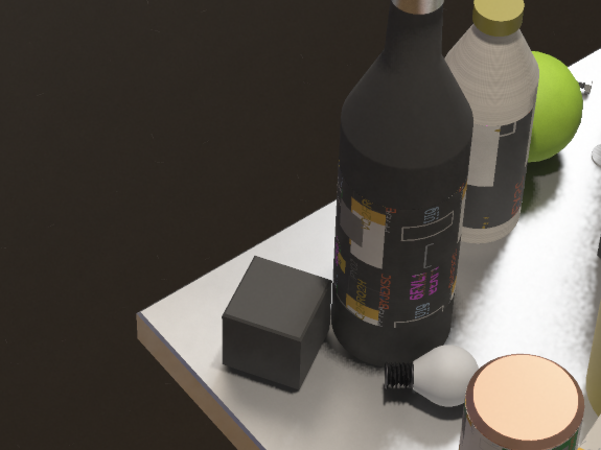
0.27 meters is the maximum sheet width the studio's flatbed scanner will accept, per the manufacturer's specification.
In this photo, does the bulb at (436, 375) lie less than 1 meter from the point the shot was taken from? No
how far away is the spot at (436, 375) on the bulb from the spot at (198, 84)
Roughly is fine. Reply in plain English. Somewhere around 0.6 meters.
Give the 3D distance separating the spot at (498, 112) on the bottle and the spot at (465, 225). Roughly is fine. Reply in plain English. Around 0.1 meters, point to point.
